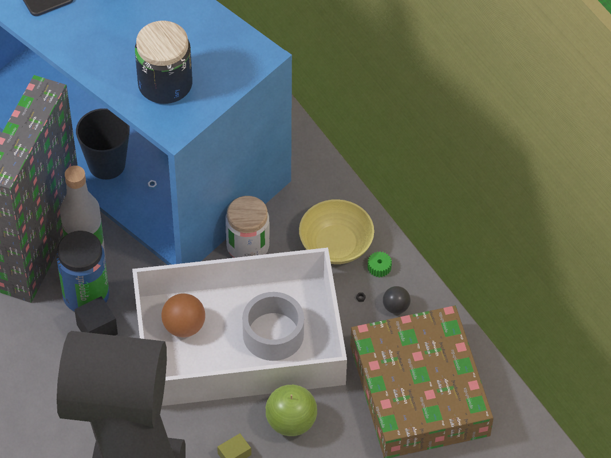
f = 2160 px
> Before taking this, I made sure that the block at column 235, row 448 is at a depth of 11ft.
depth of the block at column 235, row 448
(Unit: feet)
That's 11ft.
